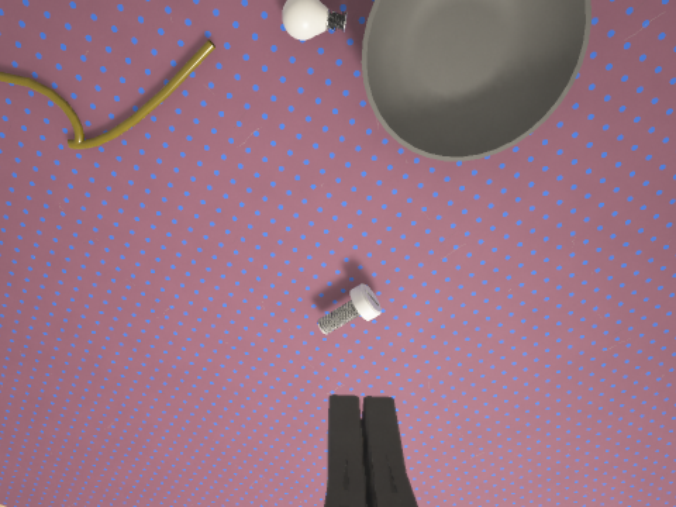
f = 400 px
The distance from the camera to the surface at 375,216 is 13 inches.
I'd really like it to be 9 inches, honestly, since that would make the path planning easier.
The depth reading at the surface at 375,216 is 13 inches.
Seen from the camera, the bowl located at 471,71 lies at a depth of 11 inches.
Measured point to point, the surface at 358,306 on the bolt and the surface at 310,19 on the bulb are 8 inches apart.
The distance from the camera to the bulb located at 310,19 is 10 inches.
